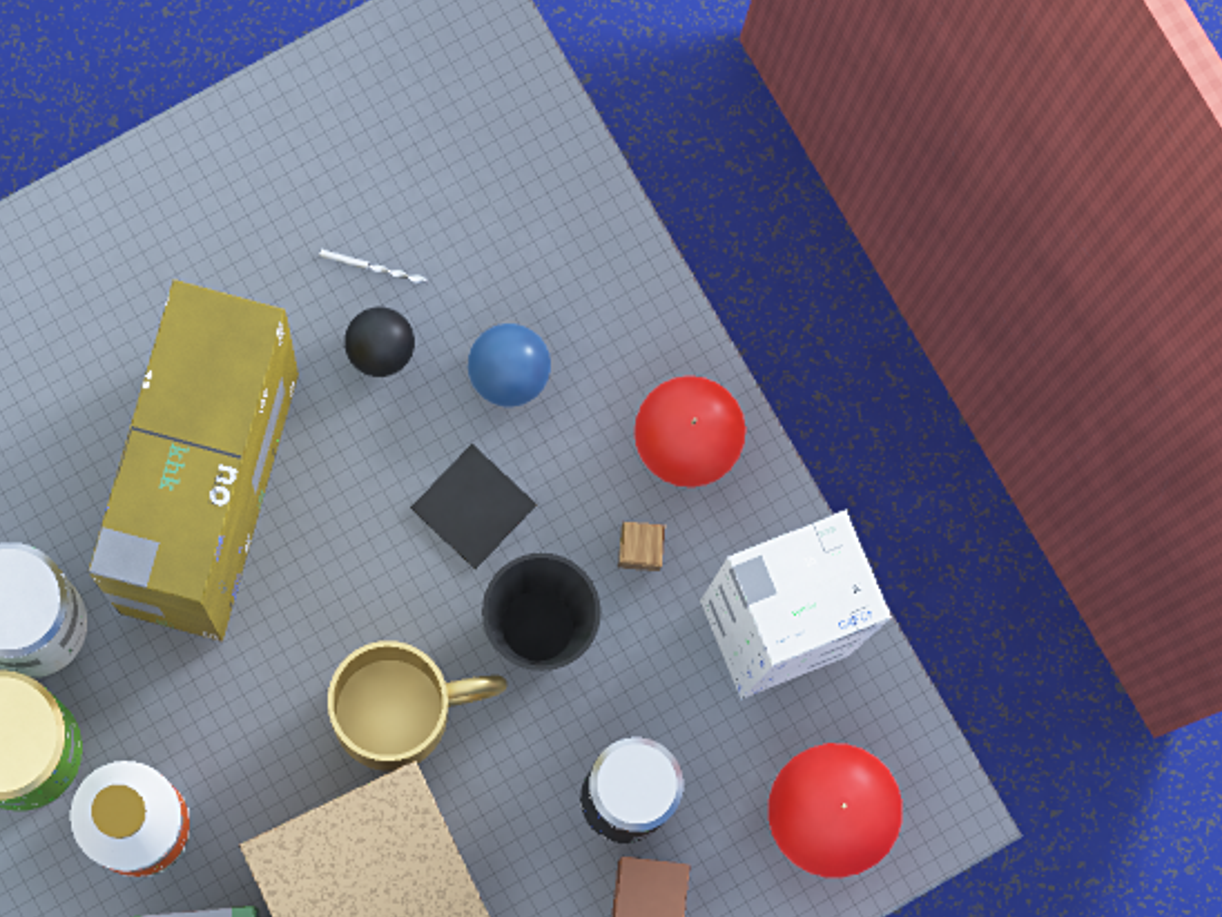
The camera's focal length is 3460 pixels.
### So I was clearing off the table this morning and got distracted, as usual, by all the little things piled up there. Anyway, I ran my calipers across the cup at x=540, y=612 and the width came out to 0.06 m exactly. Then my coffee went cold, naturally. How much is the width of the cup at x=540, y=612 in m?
0.06

